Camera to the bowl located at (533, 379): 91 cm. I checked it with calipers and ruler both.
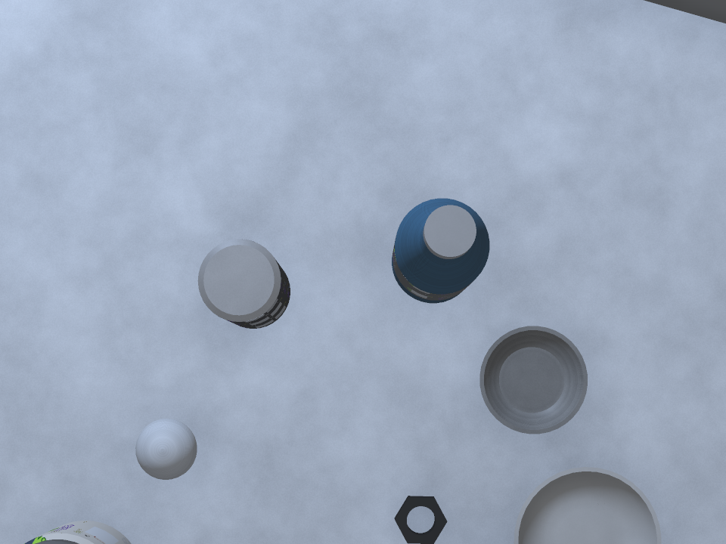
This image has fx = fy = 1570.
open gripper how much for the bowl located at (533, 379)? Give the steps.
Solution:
Depth ≈ 91.0 cm (given)
Opposite edges: (495, 342), (572, 418)
Span in pixels = √((572 − 495)² + (418 − 342)²) = 108 px
Real span = depth × span in pixels / focal length = 91.0 × 108 / 1570 = 6.3 cm
